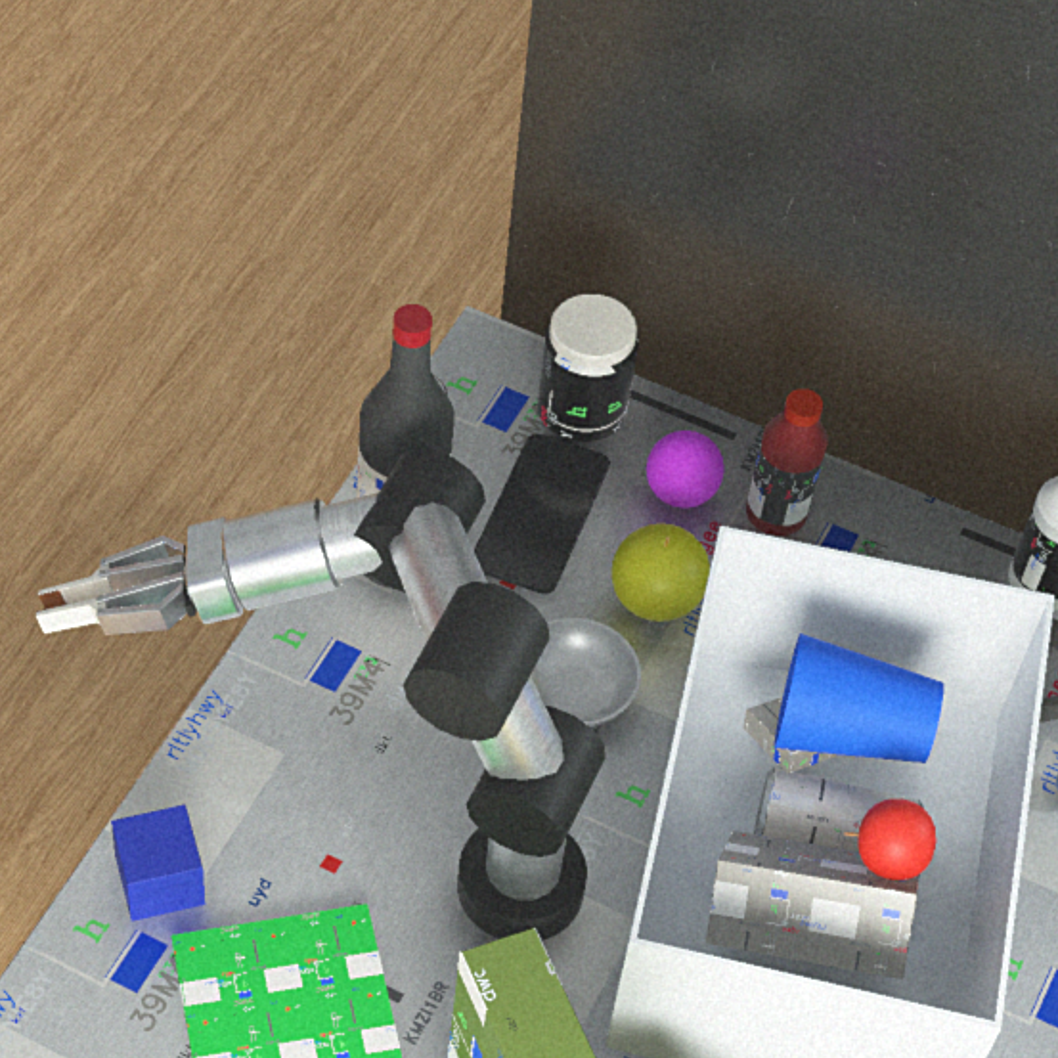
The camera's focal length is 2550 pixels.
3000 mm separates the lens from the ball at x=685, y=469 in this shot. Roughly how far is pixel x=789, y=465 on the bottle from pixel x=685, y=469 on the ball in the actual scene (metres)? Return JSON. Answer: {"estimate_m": 0.13}
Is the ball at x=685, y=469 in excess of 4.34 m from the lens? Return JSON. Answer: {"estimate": false}
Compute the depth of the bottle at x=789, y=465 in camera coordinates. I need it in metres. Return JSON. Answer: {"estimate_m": 2.94}
